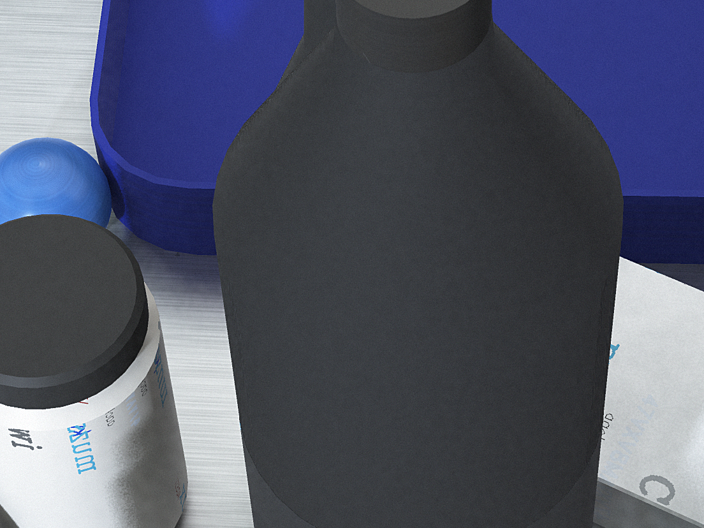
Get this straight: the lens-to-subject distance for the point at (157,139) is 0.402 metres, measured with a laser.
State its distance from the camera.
0.402 metres
